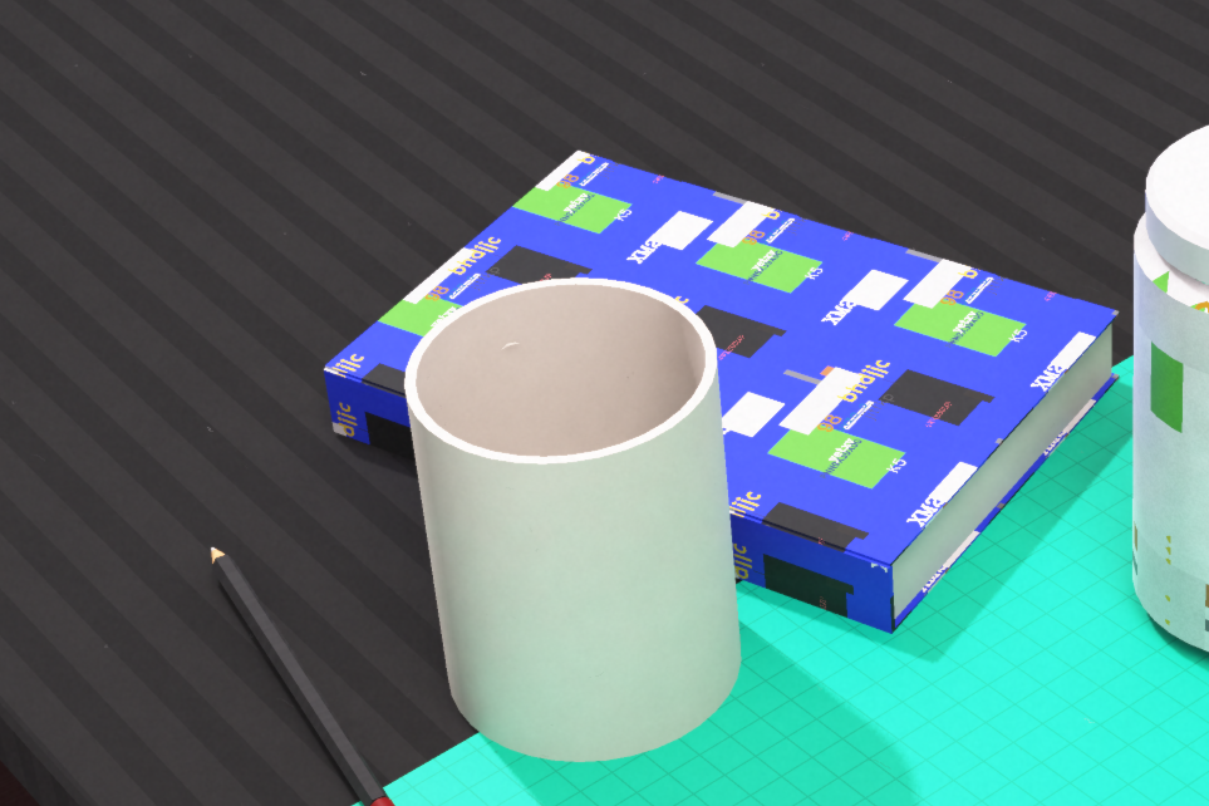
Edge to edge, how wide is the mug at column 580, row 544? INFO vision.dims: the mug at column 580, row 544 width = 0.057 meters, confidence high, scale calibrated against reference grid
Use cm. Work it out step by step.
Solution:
Actual size ≈ 5.7 cm (from the question)
Answer: 5.7 cm
